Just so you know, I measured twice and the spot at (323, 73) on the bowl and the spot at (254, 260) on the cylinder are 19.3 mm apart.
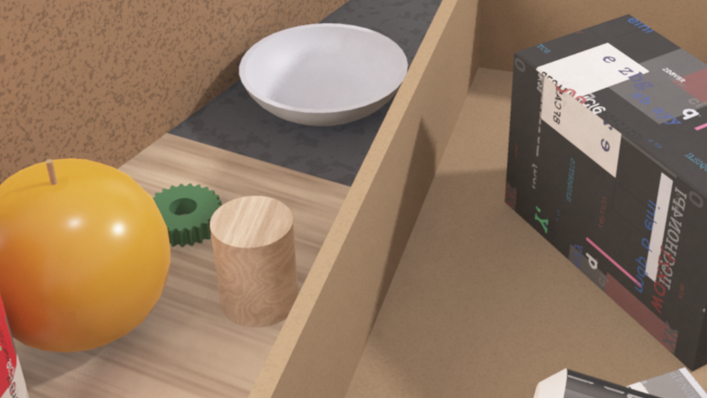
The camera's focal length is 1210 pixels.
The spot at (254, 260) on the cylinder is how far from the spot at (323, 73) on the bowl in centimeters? Roughly 19.3 cm. The 19.3 mm figure must have the wrong number or unit.
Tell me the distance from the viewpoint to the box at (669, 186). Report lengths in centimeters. Approximately 43.8 cm.
